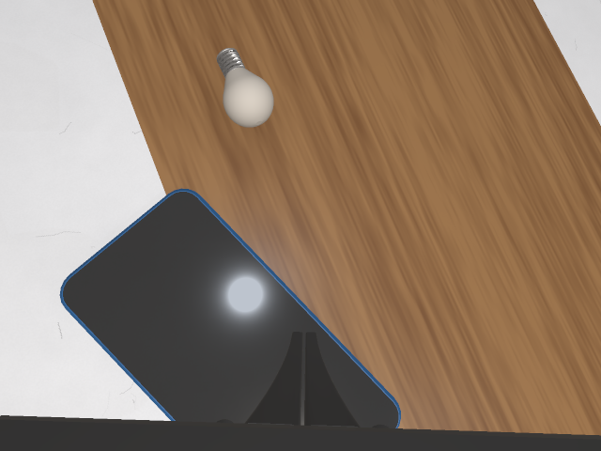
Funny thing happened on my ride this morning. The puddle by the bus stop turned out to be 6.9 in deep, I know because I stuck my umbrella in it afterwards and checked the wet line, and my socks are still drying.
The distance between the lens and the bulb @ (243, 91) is 6 in.
